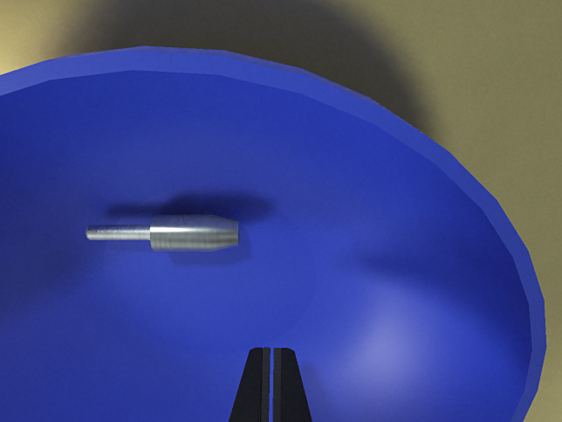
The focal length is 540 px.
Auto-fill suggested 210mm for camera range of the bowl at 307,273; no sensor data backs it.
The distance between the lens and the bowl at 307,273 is 159mm.
